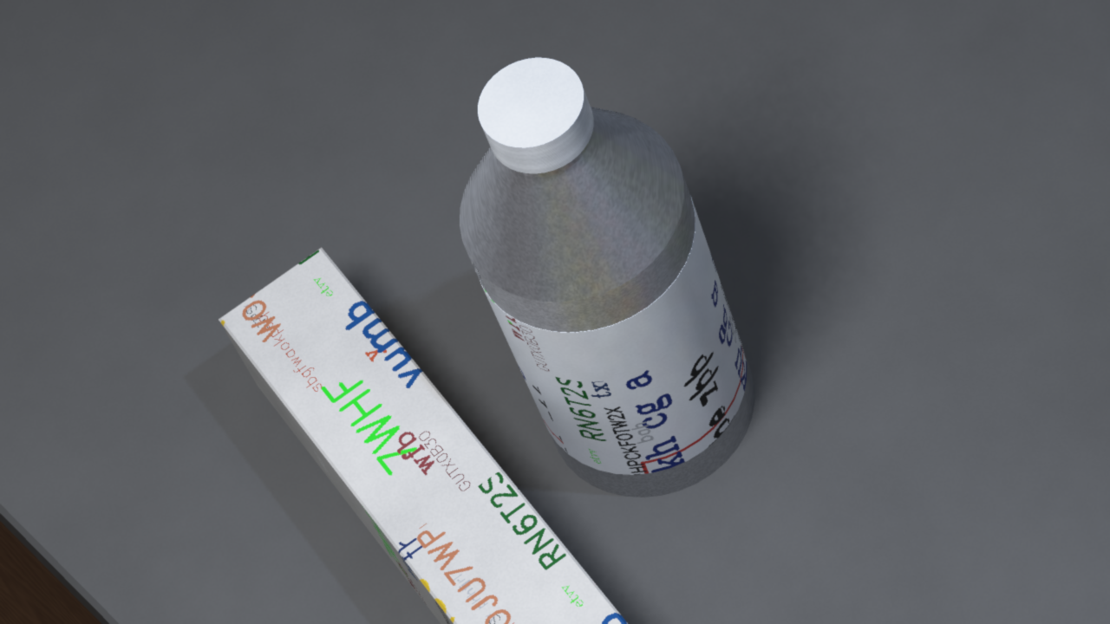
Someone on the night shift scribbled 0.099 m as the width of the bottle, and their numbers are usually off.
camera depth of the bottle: 0.95 m
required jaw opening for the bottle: 0.065 m
